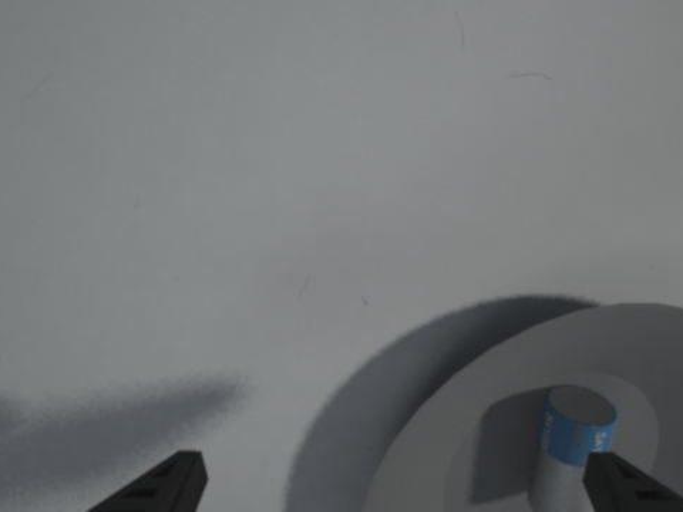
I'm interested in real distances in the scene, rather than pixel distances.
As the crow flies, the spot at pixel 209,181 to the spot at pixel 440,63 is 7.8 cm.
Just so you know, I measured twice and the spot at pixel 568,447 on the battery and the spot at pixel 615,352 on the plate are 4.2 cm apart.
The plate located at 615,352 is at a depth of 18.3 cm.
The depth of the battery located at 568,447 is 17.4 cm.
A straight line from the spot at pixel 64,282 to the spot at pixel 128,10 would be 8.1 cm long.
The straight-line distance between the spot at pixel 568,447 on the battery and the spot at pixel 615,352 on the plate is 4.2 cm.
